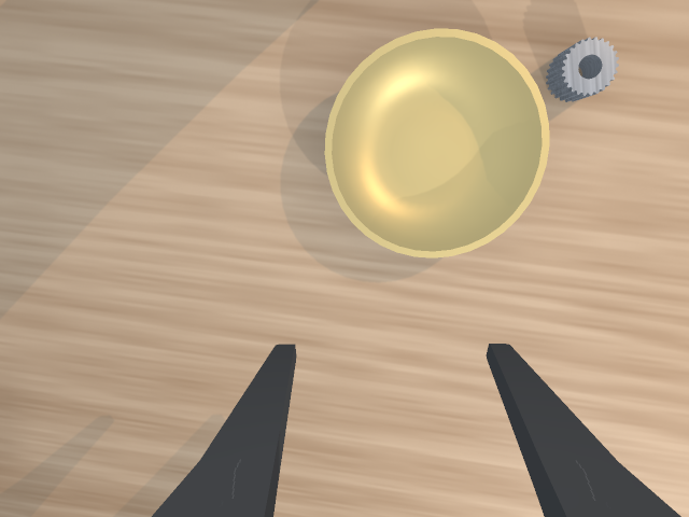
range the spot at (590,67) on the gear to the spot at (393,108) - 3 inches
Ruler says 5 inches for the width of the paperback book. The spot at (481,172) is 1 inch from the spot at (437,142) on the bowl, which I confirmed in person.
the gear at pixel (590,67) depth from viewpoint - 7 inches
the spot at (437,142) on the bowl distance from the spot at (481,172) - 1 inch
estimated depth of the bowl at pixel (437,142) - 8 inches
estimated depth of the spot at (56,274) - 9 inches
